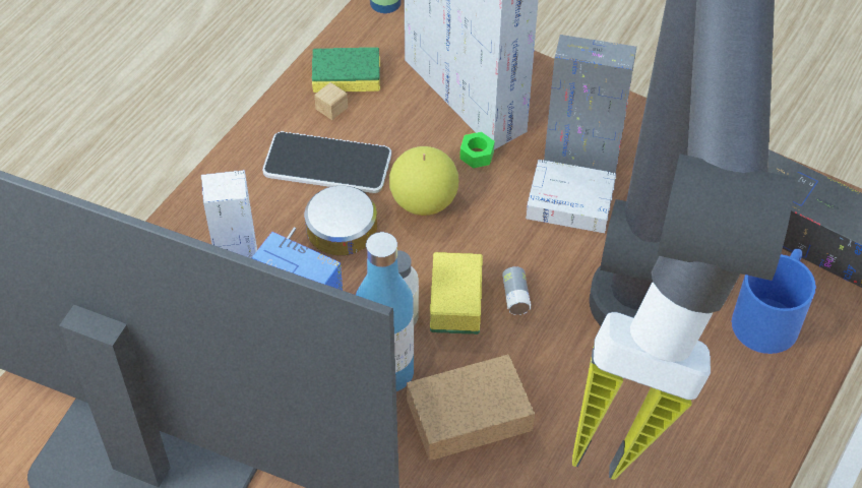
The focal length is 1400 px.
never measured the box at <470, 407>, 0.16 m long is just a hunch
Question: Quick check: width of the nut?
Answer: Somewhere near 0.04 m.

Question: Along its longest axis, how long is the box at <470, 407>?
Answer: Roughly 0.12 m.

